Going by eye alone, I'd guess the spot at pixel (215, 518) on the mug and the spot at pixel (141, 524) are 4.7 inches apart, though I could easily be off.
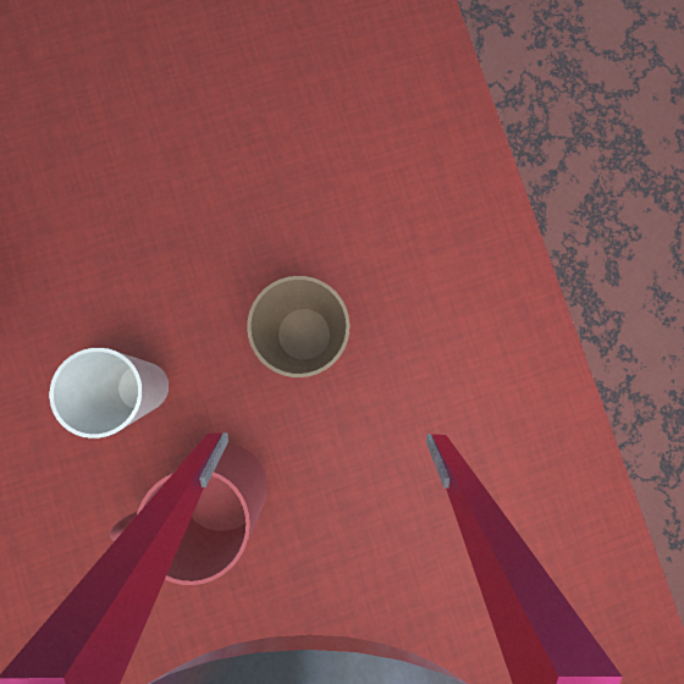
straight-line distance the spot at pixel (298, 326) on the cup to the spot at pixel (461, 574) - 12 inches.
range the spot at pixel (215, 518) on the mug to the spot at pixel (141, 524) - 11.5 inches.
